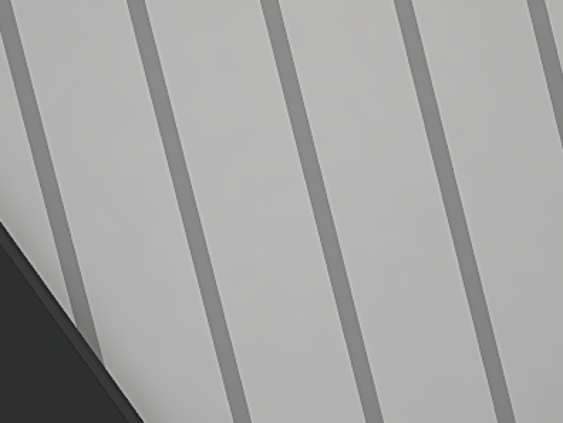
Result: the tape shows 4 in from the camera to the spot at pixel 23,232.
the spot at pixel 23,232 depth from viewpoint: 4 in
